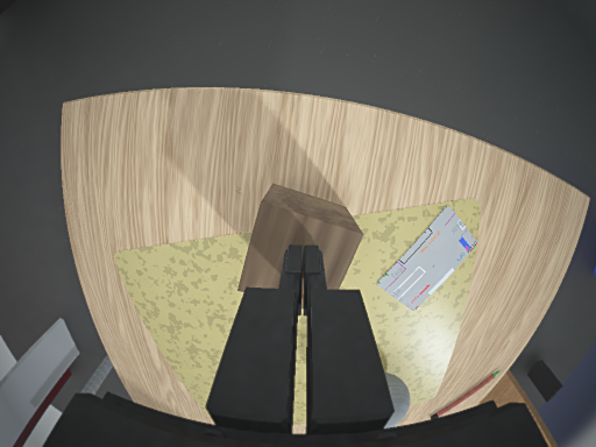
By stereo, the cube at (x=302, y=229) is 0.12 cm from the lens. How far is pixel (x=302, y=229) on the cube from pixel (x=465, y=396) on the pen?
My estimate is 0.397 meters.
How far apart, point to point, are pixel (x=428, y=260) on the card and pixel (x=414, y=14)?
About 0.958 meters.
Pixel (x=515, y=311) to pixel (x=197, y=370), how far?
Around 0.388 meters.
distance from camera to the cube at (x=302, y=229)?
It looks closer to 0.121 meters, so I'd double-check that 0.12 cm.
